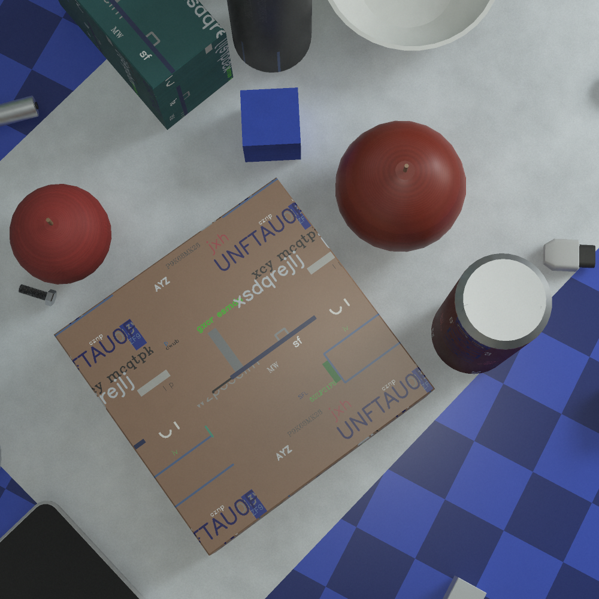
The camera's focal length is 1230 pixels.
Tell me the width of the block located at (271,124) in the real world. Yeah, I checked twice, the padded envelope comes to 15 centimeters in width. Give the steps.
Distance from the camera: about 78.2 cm
Opposite edges: (241, 126), (299, 123)
Size in pixels = sqrt((299 - 241)^2 + (126 - 123)^2) = 58 px
Actual size = distance from the camera * size in pixels / focal length = 78.2 * 58 / 1230 = 3.7 cm
